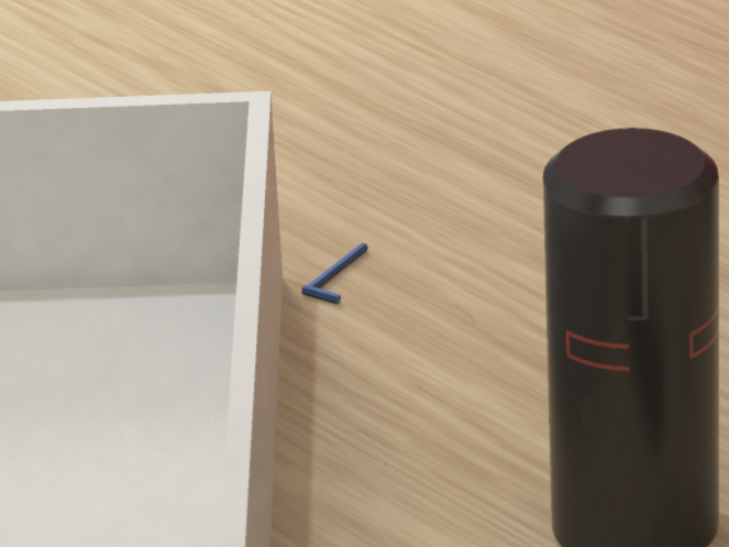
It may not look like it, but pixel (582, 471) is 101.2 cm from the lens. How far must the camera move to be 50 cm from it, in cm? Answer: 51.2 cm
